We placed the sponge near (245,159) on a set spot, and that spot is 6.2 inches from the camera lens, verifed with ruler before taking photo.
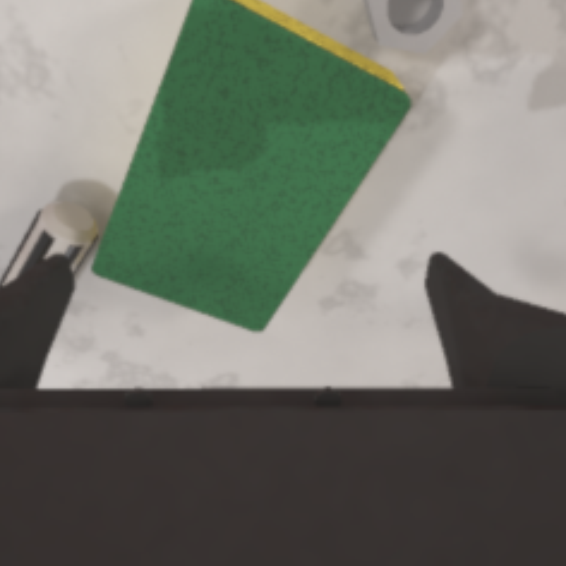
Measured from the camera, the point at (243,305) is 7.7 inches away.
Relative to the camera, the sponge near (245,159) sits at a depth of 6.2 inches.
